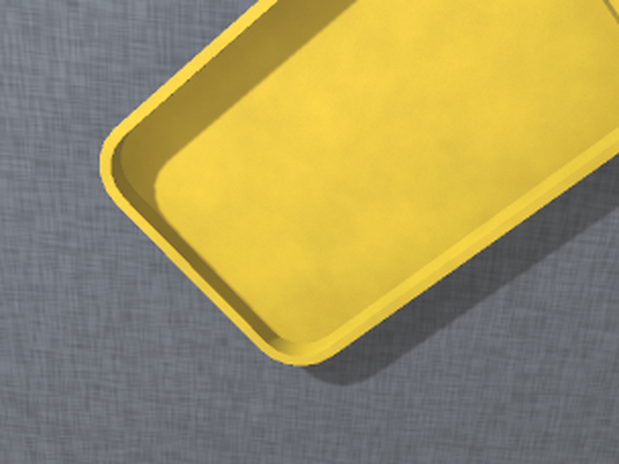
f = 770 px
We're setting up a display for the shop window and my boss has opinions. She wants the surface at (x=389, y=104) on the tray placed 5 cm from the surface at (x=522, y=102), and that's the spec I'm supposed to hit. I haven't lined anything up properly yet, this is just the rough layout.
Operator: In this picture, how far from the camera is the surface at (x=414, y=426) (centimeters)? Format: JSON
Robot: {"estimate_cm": 45.6}
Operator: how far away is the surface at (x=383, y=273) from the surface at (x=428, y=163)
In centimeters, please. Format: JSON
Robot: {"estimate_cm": 6.6}
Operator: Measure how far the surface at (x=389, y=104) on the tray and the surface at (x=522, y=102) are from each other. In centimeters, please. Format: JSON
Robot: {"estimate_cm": 6.6}
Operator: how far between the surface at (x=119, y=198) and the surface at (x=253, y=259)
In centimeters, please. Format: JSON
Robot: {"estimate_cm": 7.5}
